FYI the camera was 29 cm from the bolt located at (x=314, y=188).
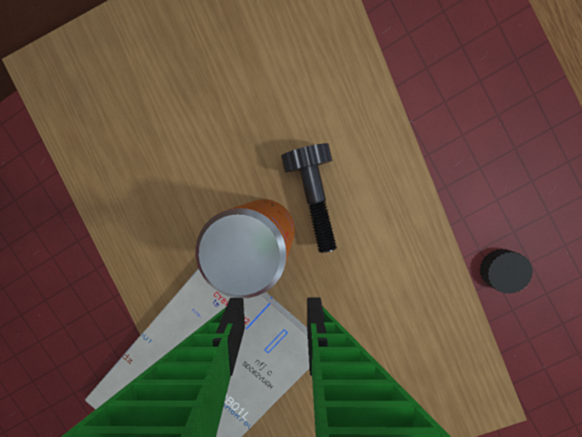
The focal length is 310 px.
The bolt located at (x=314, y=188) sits 29 cm from the camera.
